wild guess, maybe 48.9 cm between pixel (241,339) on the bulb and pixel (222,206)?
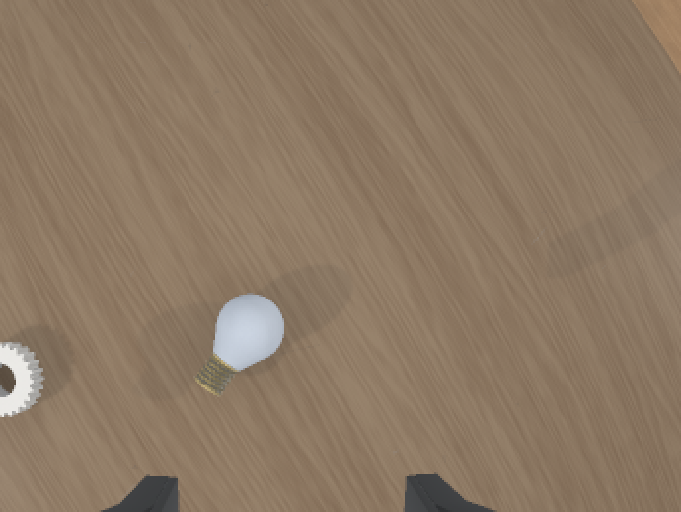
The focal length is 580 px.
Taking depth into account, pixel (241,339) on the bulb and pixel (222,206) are 6.5 cm apart.
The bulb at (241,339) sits 22.3 cm from the camera.
